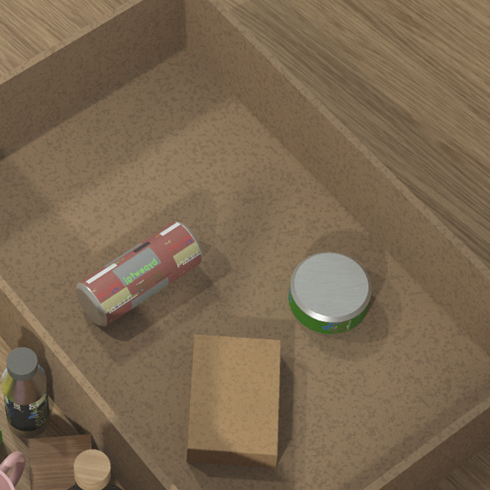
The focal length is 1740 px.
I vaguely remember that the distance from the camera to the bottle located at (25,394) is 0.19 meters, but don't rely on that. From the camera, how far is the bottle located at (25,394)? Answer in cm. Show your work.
Physical span ≈ 4.2 cm
Opposite edges: (3, 394), (46, 390)
Span in the image = √((46 − 3)² + (394 − 390)²) = 43 px
Depth = focal length × physical span ÷ span in the image = 1740 × 4.2 ÷ 43 = 170.0 cm
